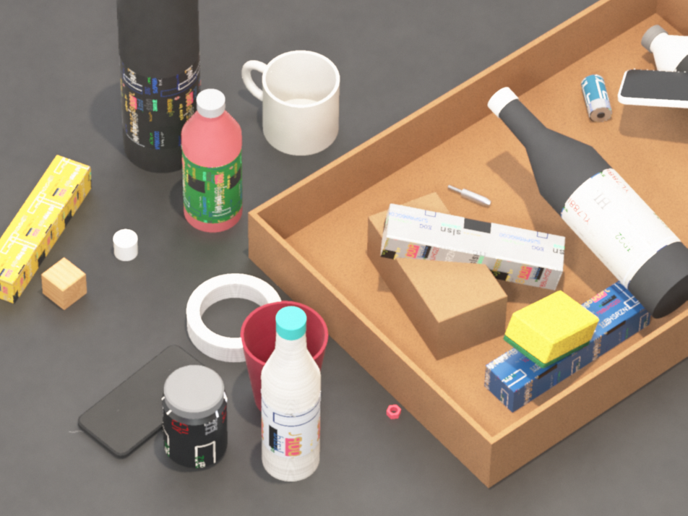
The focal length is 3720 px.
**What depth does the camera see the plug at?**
4.1 meters

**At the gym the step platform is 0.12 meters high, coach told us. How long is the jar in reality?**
0.11 meters

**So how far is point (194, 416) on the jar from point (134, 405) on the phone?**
0.13 meters

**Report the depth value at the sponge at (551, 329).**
3.86 meters

